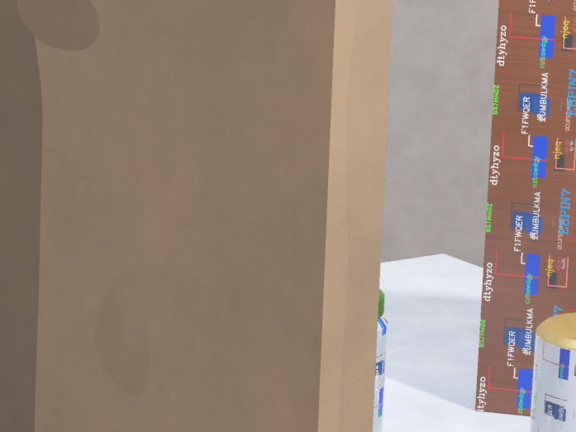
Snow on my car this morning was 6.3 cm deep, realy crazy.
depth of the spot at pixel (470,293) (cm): 192.4
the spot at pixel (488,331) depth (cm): 161.8
